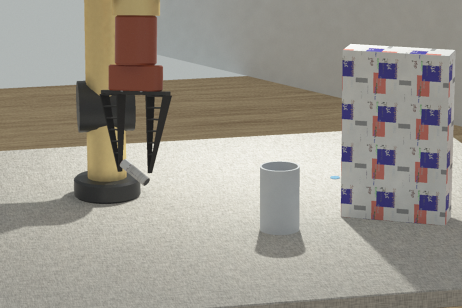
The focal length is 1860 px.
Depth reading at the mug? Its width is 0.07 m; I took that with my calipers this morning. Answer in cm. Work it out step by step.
Physical size = 7.0 cm (your figure)
Opposite edges: (260, 198), (299, 198)
Size in the image = 299 − 260 = 39 px
Depth = focal length × physical size / size in the image = 1860 × 7.0 / 39 = 333.8 cm
